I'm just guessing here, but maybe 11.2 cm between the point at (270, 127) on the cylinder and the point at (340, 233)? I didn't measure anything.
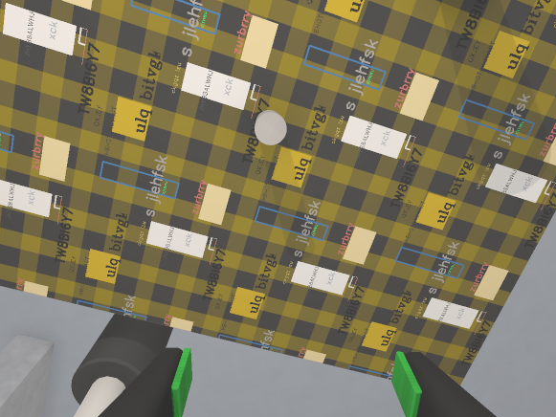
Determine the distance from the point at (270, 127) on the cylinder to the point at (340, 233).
The 3D distance between the point at (270, 127) on the cylinder and the point at (340, 233) comes to 15.6 cm.
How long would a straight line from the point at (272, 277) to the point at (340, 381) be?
The point at (272, 277) and the point at (340, 381) are 102.1 cm apart.
